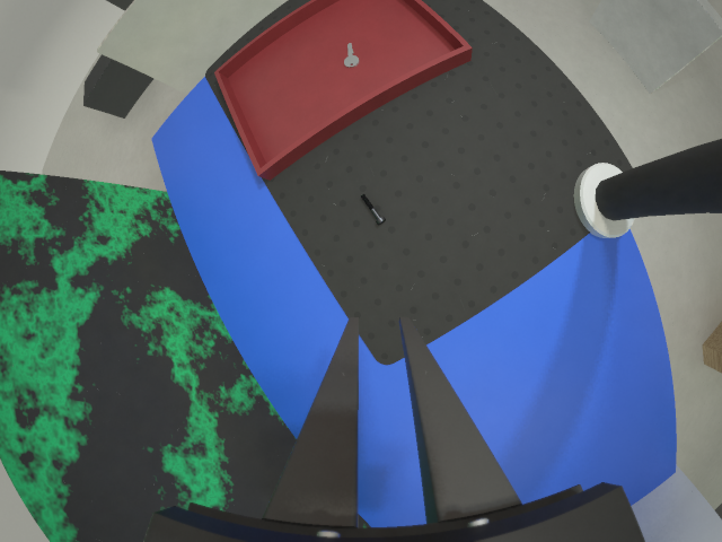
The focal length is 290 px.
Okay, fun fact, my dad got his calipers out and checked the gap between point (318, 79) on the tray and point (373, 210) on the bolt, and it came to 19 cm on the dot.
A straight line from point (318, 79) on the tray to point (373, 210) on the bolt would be 19 cm long.
